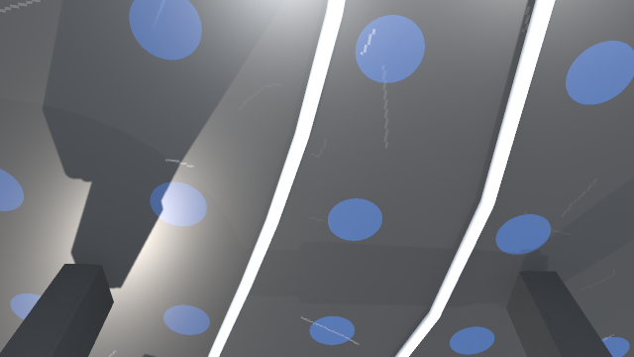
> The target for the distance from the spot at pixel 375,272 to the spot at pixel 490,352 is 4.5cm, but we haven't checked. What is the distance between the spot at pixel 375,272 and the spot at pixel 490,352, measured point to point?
5.1cm
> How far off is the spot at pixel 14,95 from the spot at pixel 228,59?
4.5cm
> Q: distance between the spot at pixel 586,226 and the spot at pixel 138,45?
10.9cm
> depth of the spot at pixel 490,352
14.1cm
